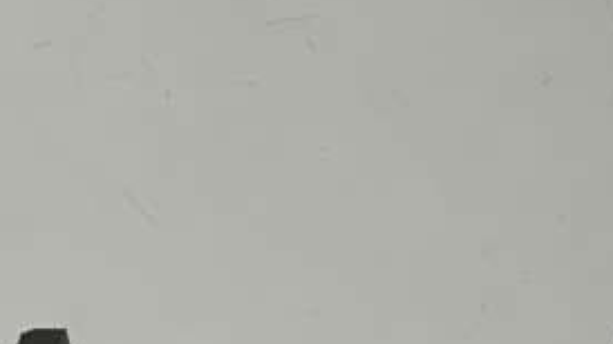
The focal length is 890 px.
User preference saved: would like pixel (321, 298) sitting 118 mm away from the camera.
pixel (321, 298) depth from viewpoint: 258 mm.
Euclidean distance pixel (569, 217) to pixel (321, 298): 73 mm.
